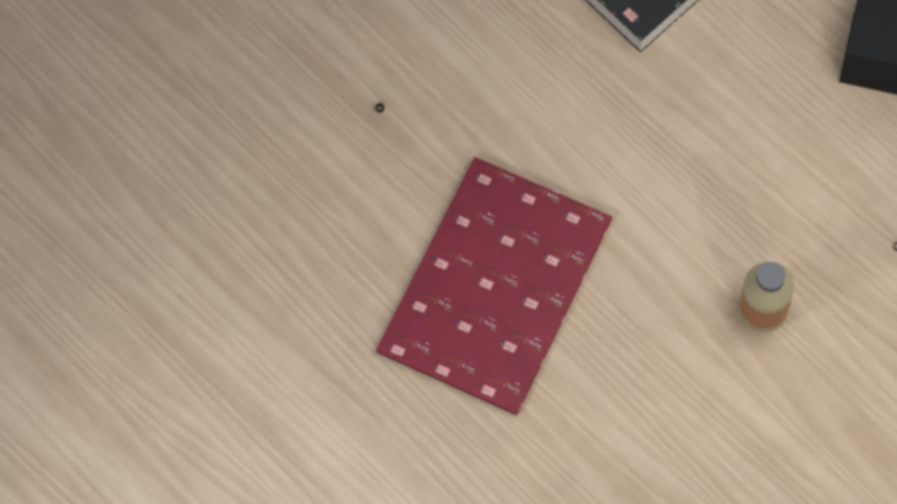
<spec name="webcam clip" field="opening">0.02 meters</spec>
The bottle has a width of 0.05 meters.
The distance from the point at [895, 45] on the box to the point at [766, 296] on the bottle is 0.33 meters.
